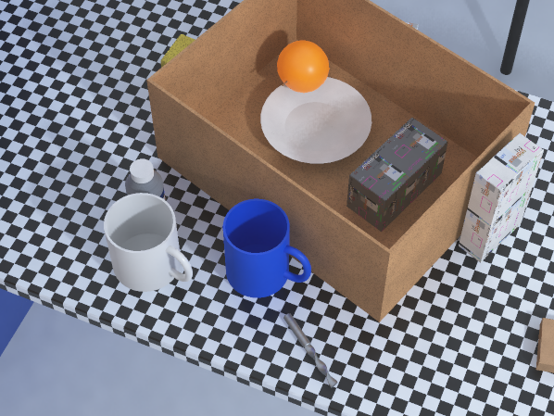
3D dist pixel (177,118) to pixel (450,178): 0.39 m.
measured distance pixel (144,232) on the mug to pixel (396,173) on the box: 0.35 m.
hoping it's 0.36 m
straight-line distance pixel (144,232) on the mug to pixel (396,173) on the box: 0.35 m.
